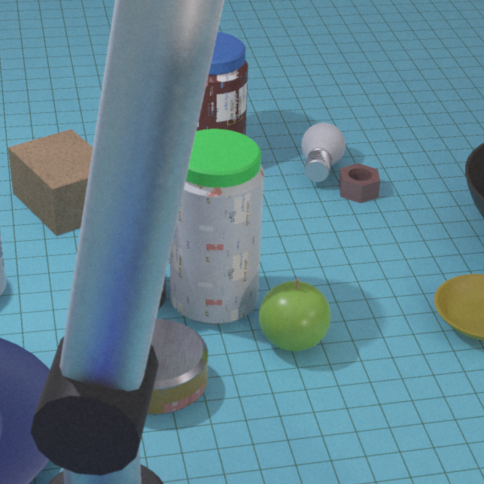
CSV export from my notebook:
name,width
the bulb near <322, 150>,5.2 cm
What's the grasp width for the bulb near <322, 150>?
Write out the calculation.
Real span: about 5.2 cm (as stated)
Answer: 5.2 cm
